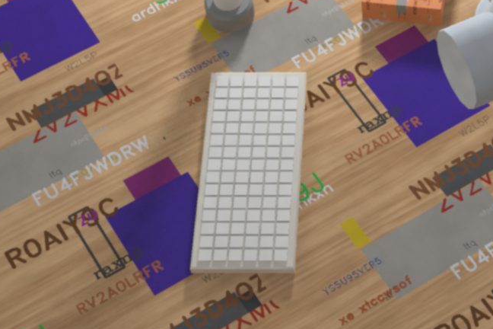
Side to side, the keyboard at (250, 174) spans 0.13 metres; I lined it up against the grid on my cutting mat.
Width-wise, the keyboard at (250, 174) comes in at 0.13 metres.
